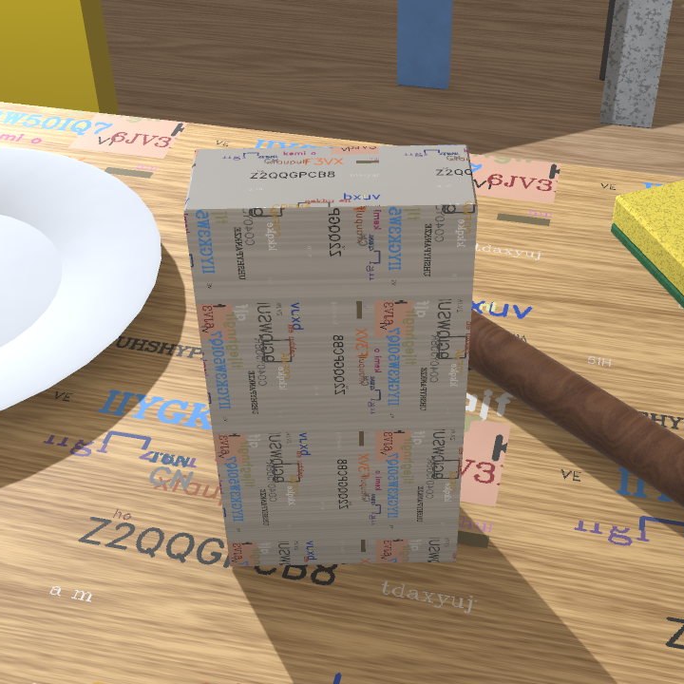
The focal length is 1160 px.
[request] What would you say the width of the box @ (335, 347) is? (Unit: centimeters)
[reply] about 9.2 cm
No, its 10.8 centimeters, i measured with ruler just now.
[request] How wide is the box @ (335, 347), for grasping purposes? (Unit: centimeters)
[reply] 10.8 cm
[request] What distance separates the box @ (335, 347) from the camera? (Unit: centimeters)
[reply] about 47 cm
